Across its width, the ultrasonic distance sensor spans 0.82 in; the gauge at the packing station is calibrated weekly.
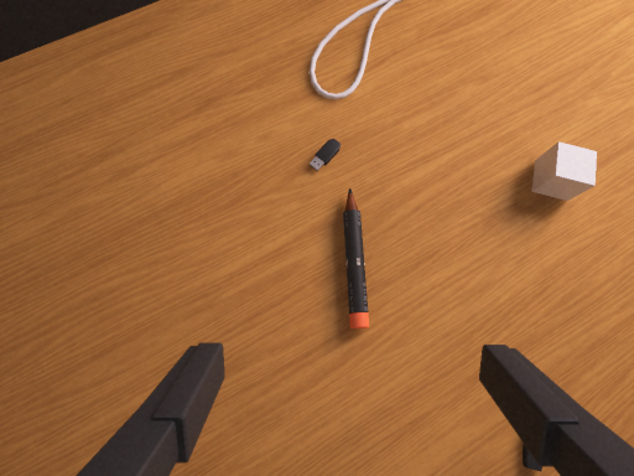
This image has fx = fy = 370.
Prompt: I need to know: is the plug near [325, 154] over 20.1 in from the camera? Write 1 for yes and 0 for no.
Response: 0

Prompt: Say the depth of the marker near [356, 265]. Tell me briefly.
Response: Looks like 14 in.

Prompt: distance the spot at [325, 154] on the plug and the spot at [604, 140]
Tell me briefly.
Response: approx 12.9 in

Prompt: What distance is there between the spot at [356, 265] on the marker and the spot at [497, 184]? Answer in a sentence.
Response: The distance is about 7.5 in.

